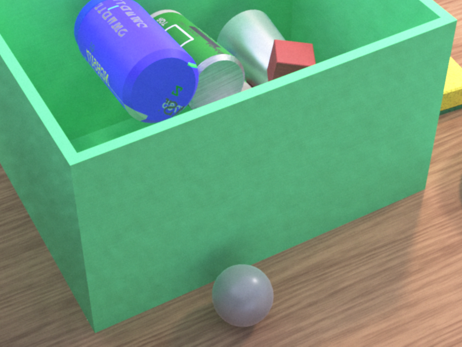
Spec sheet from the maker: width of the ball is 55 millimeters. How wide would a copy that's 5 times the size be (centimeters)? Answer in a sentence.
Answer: That would be 27.5 centimeters.
